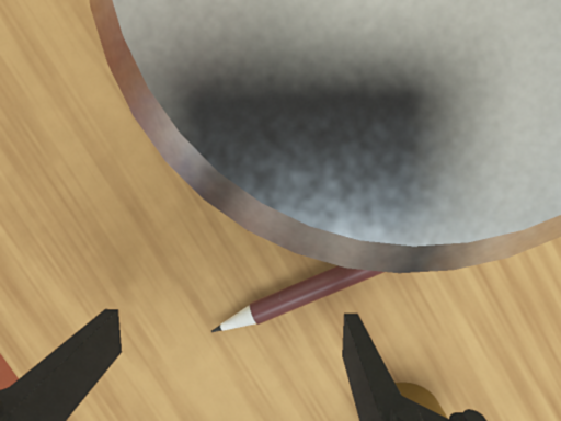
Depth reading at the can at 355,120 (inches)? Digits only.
1.2

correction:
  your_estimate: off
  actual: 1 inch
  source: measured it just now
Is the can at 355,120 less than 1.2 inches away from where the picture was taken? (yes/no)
Yes.

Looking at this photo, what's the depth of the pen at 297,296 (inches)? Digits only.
4.8

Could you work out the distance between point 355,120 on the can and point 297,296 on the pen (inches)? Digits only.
4.1

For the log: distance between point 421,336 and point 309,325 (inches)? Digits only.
1.7

